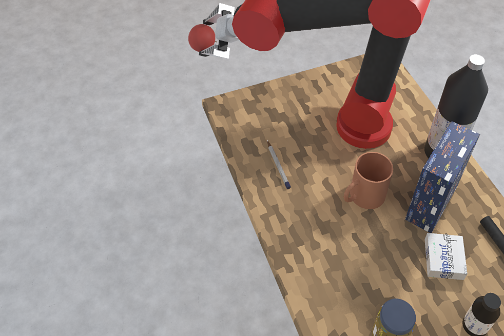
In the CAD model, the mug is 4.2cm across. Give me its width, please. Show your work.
Real span ≈ 4.2 cm (given)
Answer: 4.2 cm
